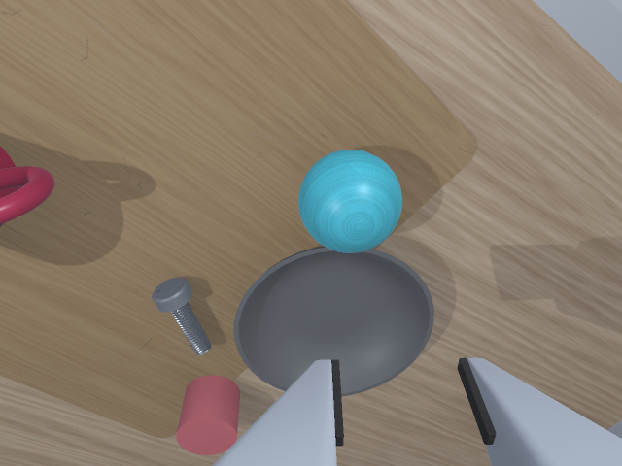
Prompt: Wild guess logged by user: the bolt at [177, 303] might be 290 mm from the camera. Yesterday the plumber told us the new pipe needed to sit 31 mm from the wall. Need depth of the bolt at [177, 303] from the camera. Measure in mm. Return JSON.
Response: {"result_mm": 259}

